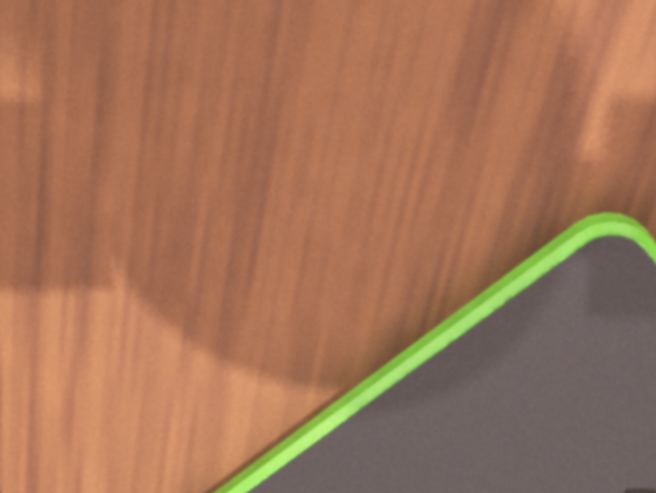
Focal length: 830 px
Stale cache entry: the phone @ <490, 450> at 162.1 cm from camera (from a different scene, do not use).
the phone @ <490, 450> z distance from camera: 18.3 cm
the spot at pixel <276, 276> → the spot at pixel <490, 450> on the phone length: 6.1 cm
